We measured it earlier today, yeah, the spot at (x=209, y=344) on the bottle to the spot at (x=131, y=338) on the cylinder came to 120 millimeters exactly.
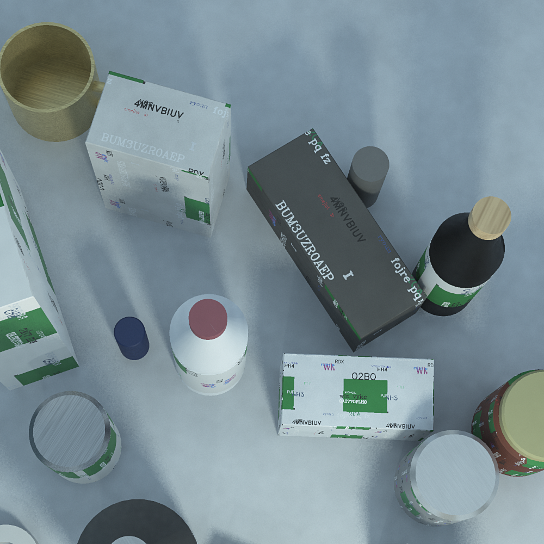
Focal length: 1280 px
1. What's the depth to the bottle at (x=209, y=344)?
~977 millimeters
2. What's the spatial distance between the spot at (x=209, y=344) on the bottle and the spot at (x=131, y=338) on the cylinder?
120 millimeters
